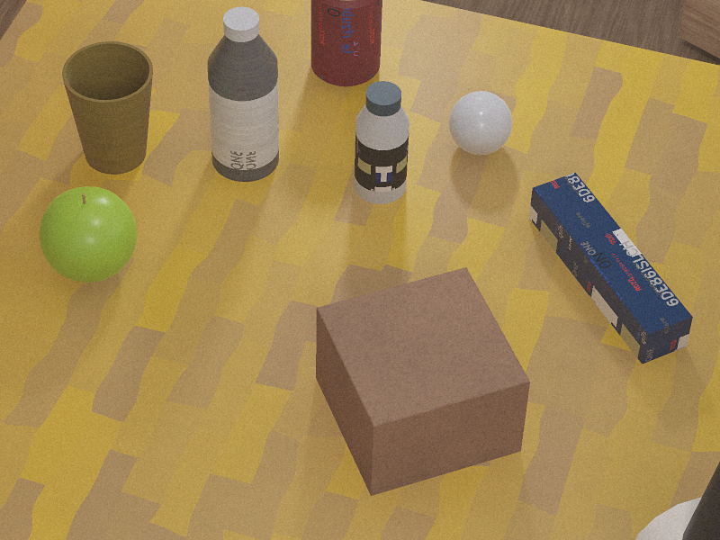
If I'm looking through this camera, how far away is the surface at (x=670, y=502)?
1.54 metres
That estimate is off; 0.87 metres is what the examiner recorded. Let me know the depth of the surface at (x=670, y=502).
0.87 metres
